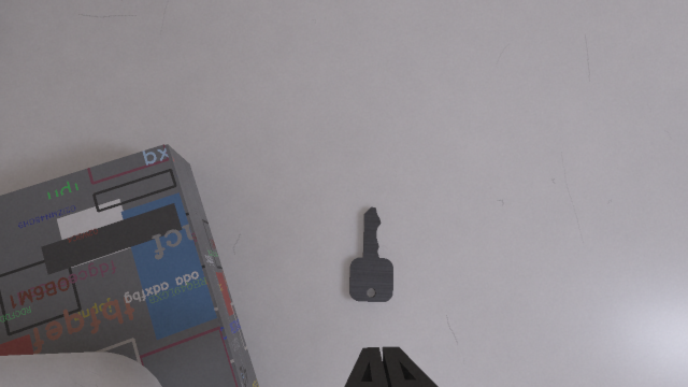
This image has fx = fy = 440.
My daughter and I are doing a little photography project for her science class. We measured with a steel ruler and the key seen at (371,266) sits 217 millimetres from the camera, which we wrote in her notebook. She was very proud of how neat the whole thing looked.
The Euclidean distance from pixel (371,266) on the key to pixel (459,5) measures 156 millimetres.
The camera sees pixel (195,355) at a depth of 174 millimetres.
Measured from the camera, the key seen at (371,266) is 217 millimetres away.
